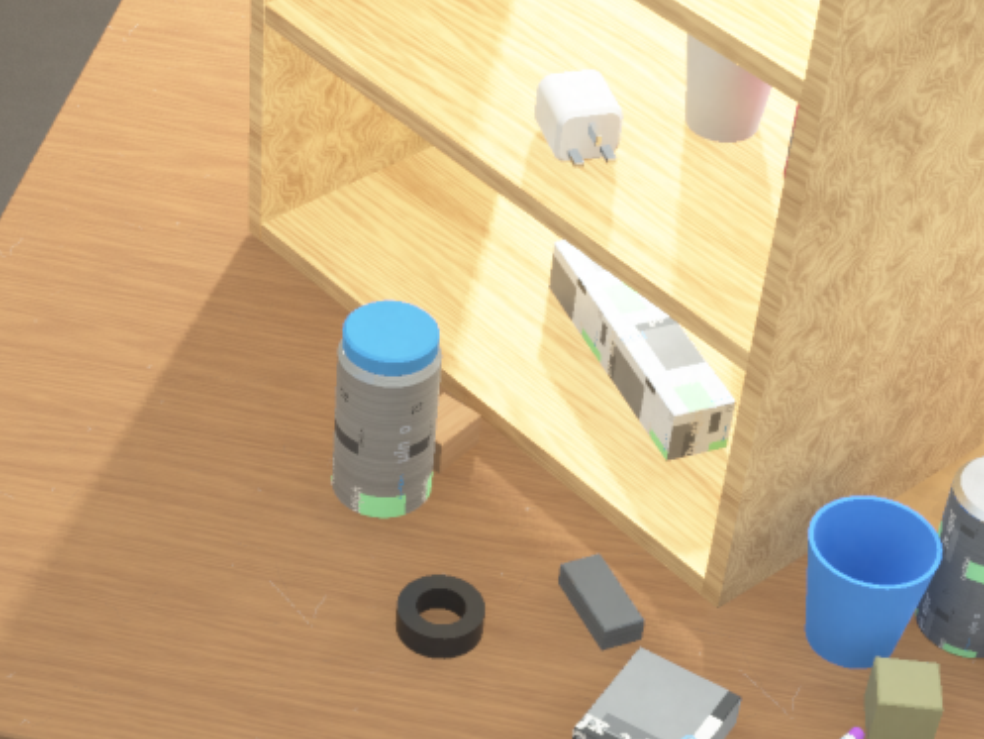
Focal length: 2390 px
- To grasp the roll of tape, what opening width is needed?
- 0.05 m
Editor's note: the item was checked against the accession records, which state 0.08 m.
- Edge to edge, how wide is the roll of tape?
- 0.08 m
